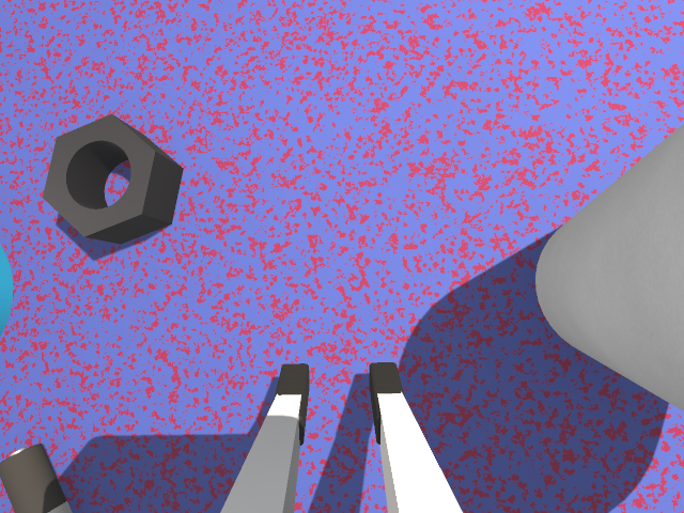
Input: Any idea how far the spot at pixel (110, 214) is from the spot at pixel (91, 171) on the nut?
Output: 2.8 centimetres
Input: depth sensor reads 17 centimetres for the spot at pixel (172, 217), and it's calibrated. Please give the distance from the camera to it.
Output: 17 centimetres
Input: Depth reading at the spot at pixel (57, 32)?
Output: 18.6 centimetres
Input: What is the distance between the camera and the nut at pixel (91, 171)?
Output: 16.7 centimetres
